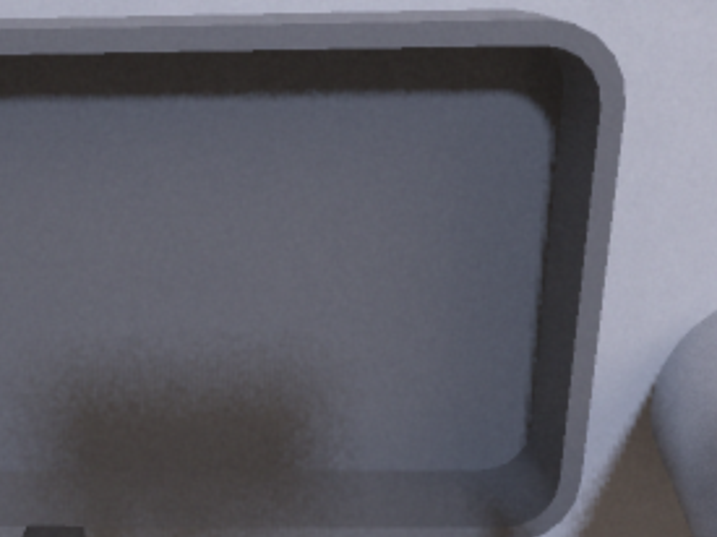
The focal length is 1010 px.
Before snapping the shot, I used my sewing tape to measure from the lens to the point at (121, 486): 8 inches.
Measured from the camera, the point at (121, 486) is 8 inches away.
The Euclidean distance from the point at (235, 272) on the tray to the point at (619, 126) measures 3 inches.
